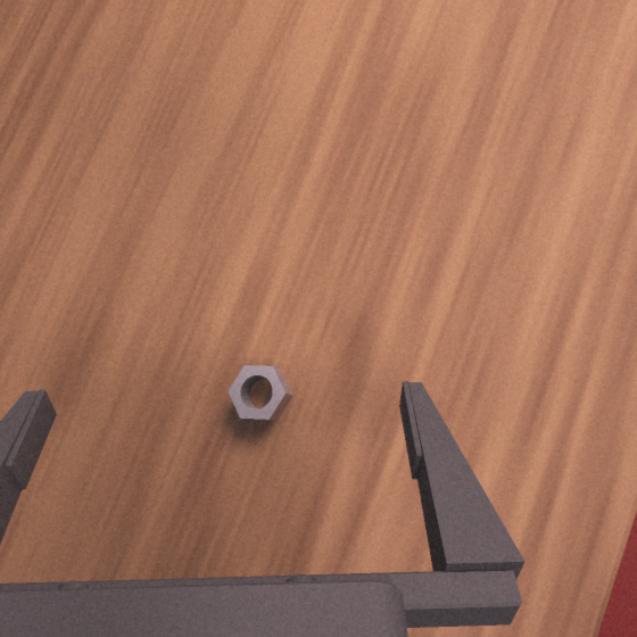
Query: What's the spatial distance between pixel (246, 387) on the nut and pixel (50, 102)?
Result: 17.6 centimeters.
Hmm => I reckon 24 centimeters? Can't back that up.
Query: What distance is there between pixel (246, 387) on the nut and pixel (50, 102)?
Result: 17.6 centimeters.
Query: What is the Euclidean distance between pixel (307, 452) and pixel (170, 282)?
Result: 9.1 centimeters.
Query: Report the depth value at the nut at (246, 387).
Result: 21.4 centimeters.
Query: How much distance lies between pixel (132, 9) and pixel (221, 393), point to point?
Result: 19.2 centimeters.
